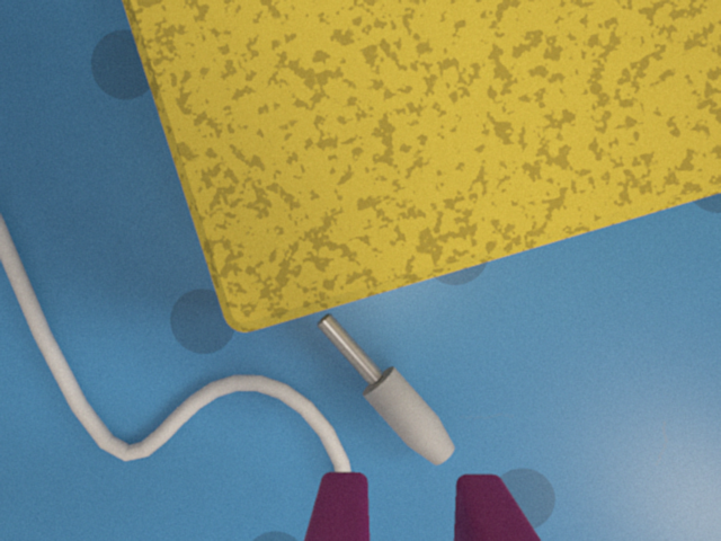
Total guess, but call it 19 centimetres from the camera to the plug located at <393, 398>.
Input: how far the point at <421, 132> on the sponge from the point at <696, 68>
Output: 4.4 centimetres
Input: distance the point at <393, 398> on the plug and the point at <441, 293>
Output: 2.5 centimetres
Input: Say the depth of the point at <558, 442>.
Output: 13.4 centimetres
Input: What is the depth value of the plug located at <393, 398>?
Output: 12.5 centimetres
